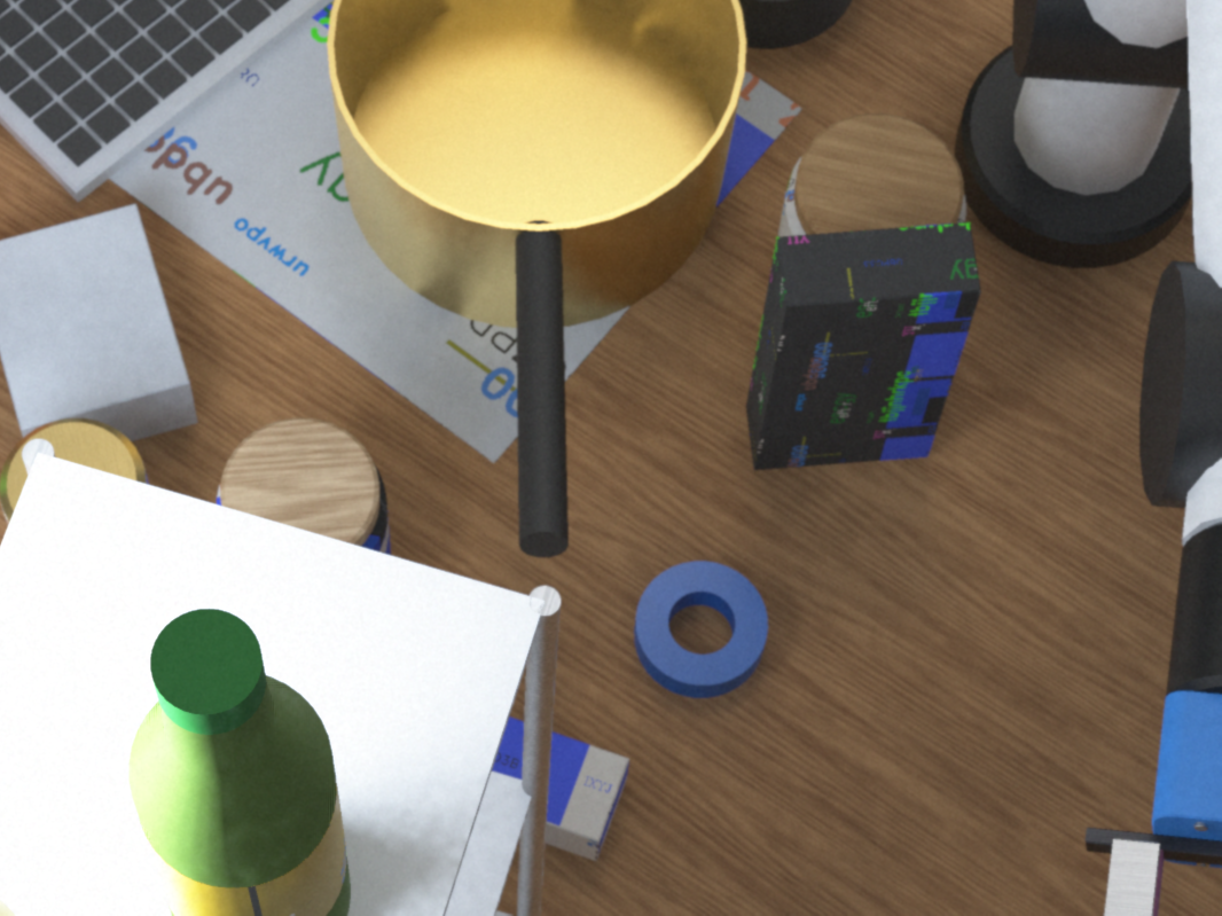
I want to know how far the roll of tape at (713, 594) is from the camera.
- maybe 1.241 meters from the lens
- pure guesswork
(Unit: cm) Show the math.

Physical size ≈ 6.3 cm
Edge pixels: (634, 629), (767, 629)
Apparent size = 767 - 634 = 133 px
Focal length ≈ 3280 px
Depth = focal length * physical size / apparent size = 3280 * 6.3 / 133 = 155.4 cm
